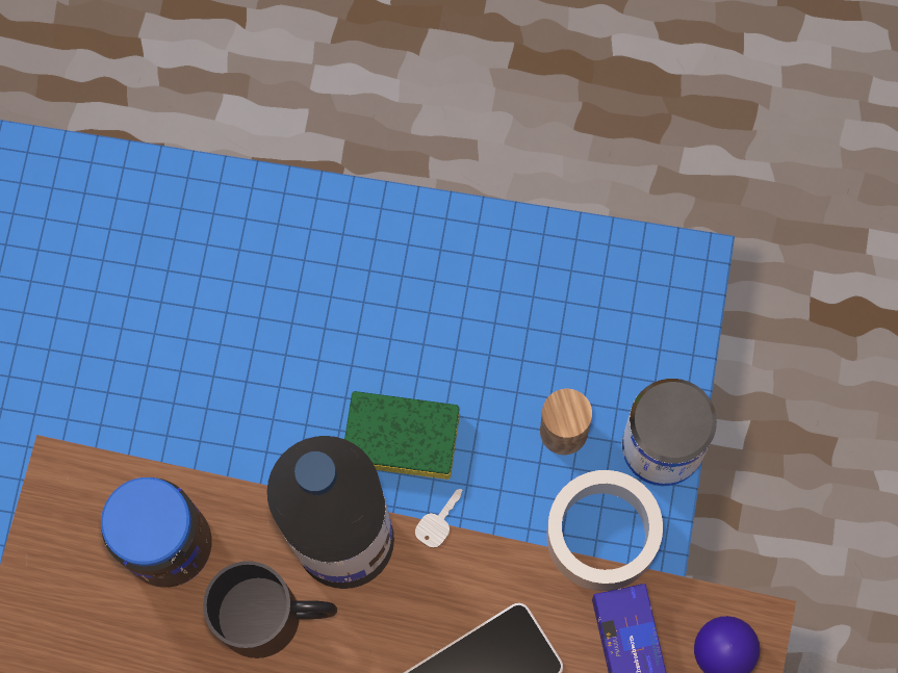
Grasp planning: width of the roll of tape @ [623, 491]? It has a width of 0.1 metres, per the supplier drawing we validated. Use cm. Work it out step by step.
Actual size = 10.0 cm (from the question)
Answer: 10.0 cm
